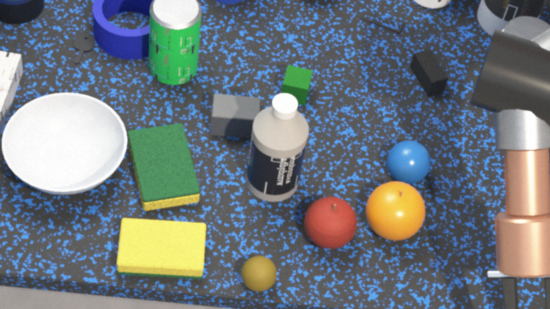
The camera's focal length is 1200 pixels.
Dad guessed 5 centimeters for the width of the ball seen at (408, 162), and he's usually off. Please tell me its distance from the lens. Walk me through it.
True size ≈ 5.5 cm
Endpoints: (387, 162), (430, 162)
Size in the image = 430 - 387 = 43 px
Depth = focal length × true size / size in the image = 1200 × 5.5 / 43 = 153.5 cm
